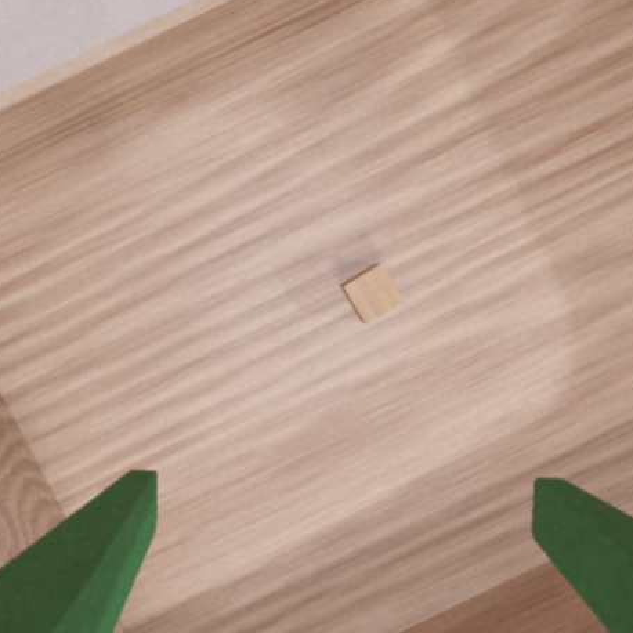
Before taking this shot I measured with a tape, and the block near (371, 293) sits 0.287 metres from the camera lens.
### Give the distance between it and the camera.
0.287 metres

